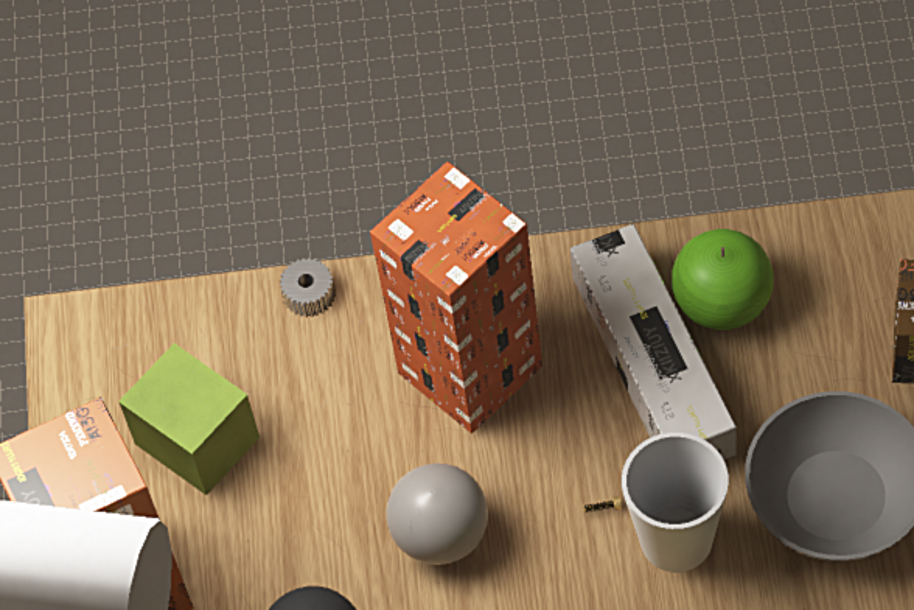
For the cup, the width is 0.06 metres.
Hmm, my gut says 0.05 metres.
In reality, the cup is 0.06 metres wide.
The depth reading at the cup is 1.99 metres.
